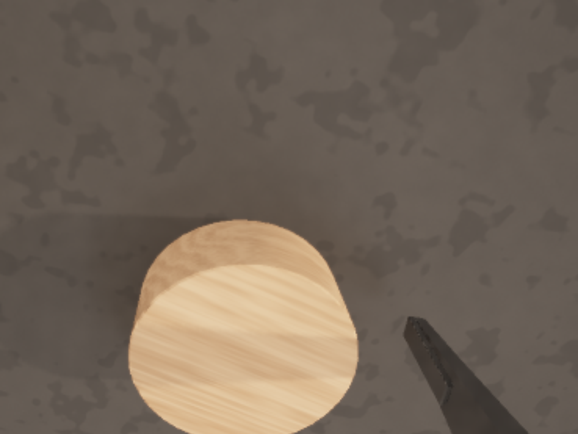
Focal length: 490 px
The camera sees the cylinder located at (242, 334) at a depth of 111 mm.
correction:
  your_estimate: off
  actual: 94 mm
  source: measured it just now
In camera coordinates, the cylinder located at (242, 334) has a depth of 94 mm.
